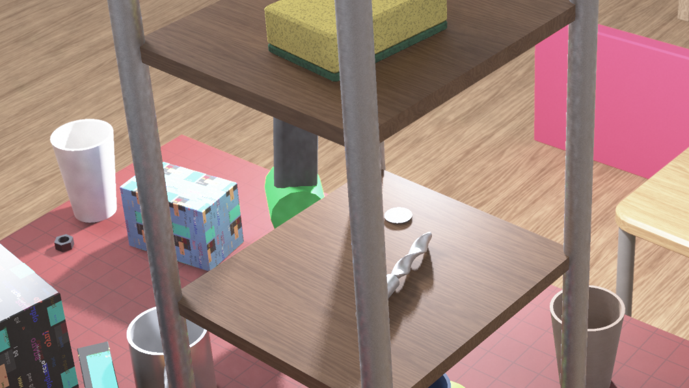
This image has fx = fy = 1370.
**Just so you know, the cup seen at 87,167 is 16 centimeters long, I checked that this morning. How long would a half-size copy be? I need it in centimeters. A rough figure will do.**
8 centimeters

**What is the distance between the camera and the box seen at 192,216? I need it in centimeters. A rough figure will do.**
Roughly 199 centimeters

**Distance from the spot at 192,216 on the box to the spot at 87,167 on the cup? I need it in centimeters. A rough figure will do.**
Roughly 22 centimeters

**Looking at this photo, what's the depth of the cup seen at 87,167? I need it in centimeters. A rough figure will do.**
Roughly 209 centimeters

